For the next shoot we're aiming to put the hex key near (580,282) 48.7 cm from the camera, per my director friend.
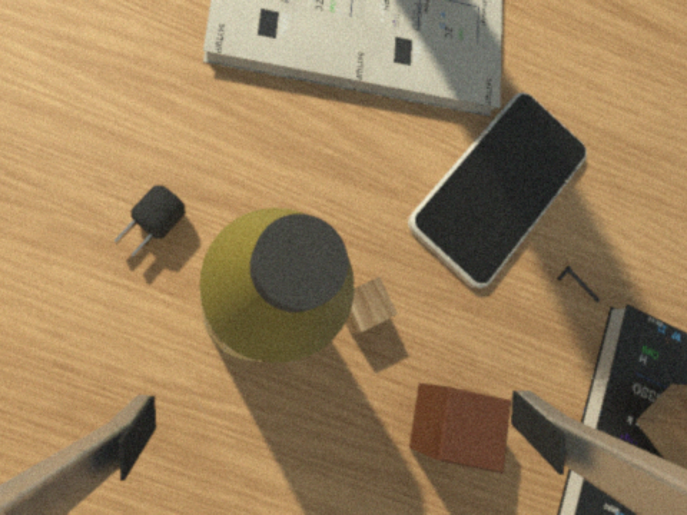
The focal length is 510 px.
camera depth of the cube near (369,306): 30.3 cm
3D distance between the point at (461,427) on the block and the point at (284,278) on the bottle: 17.8 cm
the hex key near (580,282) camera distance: 37.1 cm
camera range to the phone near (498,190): 36.2 cm
